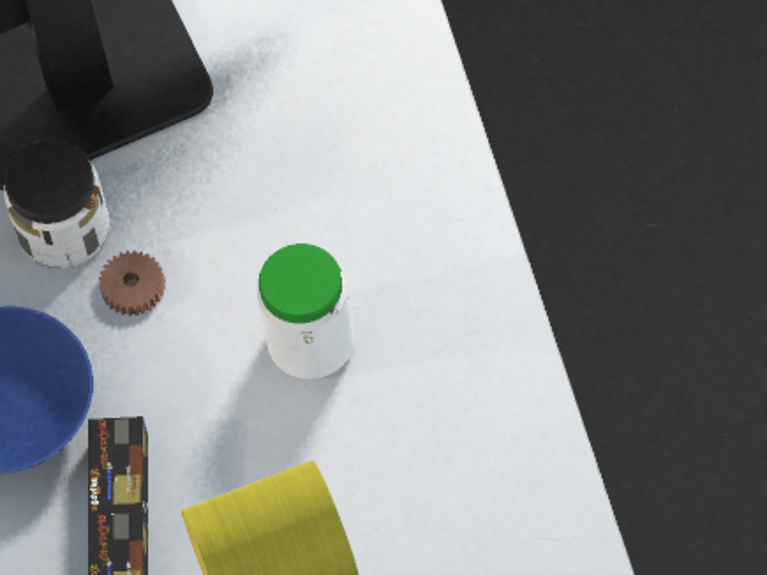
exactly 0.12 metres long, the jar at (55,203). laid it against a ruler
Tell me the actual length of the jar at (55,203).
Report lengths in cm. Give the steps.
Real size = 12.0 cm (from the question)
No estimate is needed, so the answer is 12.0 cm.
